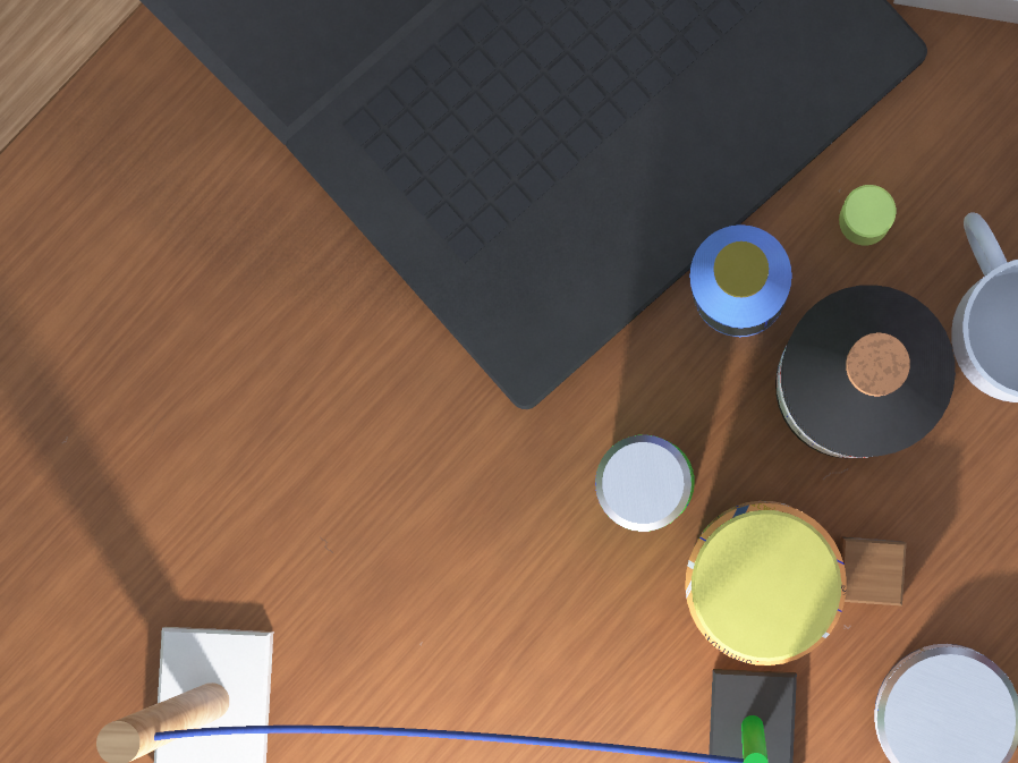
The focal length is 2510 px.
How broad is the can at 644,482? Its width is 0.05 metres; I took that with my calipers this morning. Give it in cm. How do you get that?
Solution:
Physical size = 5.0 cm, as given
So the width is 5.0 cm.
